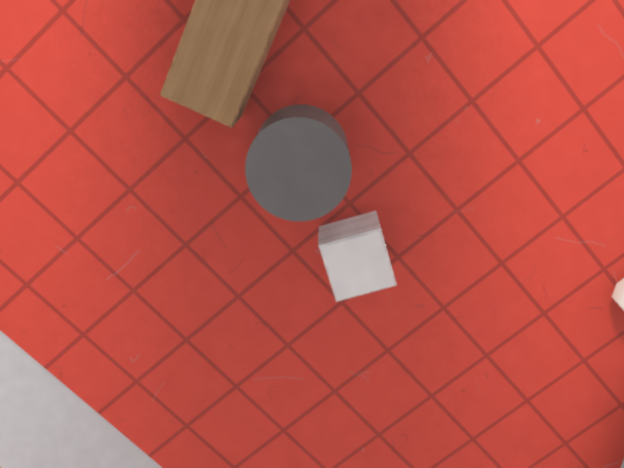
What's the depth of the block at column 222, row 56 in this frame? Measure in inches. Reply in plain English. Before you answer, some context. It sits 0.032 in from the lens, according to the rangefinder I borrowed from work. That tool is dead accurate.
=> Roughly 9.7 in. The 0.032 in figure must have the wrong number or unit.
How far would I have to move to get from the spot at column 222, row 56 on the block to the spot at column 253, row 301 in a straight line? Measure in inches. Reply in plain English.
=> Roughly 4.9 in in a straight line.
